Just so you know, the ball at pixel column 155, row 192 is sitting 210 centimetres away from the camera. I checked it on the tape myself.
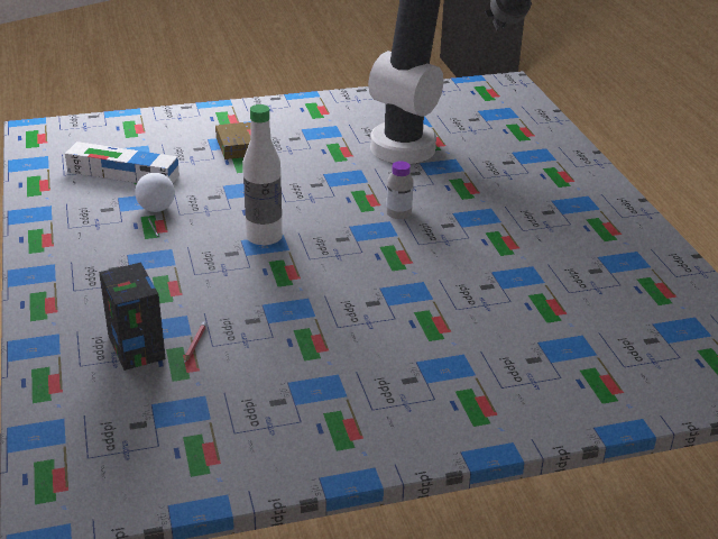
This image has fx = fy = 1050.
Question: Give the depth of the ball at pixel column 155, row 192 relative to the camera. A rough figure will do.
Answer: 210 centimetres.

